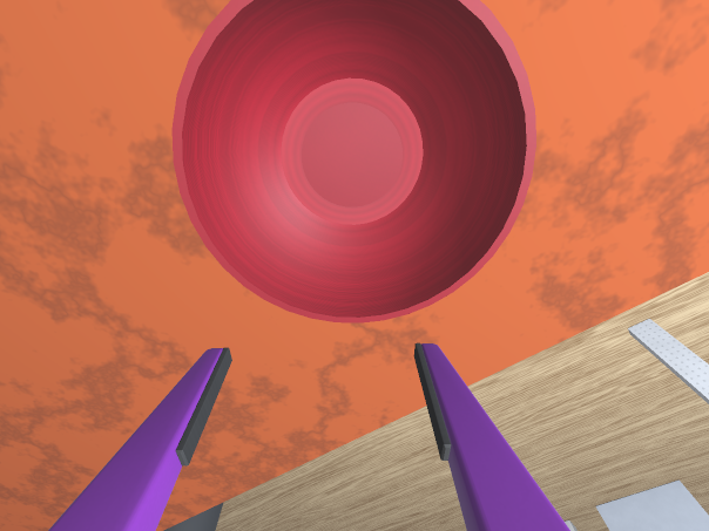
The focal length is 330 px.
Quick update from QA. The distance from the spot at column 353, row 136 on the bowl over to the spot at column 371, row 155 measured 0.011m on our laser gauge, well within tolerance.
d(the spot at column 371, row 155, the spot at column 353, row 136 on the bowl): 0.011m.
